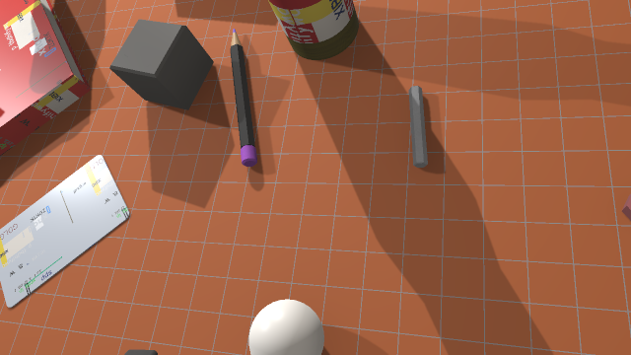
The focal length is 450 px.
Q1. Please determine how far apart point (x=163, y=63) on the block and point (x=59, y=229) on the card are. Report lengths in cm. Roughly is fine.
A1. 12 centimetres

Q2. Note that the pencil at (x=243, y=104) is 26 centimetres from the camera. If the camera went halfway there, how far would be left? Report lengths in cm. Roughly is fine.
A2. 13 centimetres

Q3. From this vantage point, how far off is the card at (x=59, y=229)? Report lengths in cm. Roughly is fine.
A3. 27 centimetres

